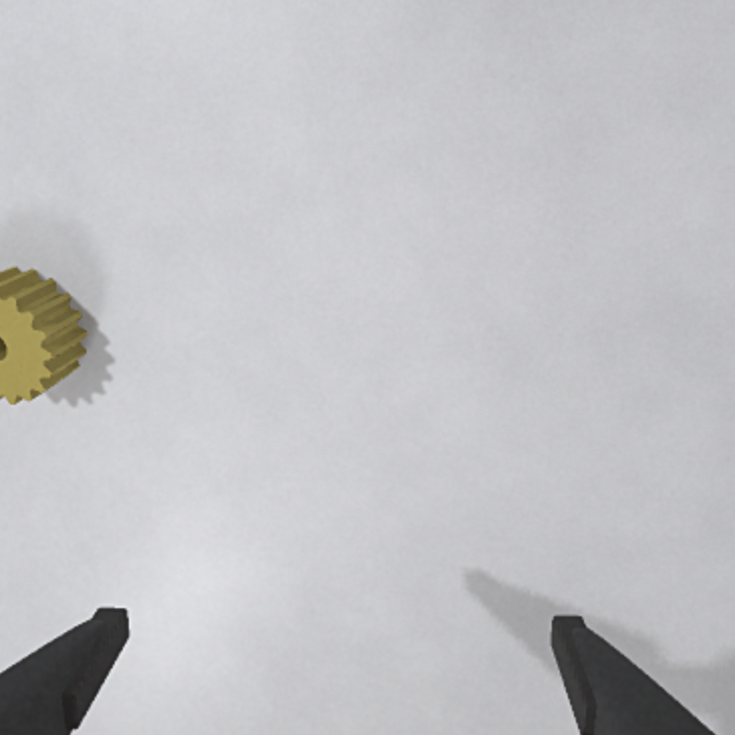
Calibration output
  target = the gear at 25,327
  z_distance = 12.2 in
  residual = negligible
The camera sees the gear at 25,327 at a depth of 12.2 in.
